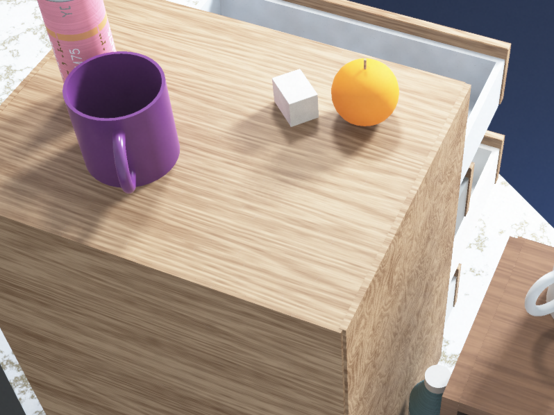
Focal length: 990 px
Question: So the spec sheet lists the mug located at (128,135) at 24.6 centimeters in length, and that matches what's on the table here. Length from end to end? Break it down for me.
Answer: True span = 24.6 cm, as given
There's nothing to calculate: the length is 24.6 cm.
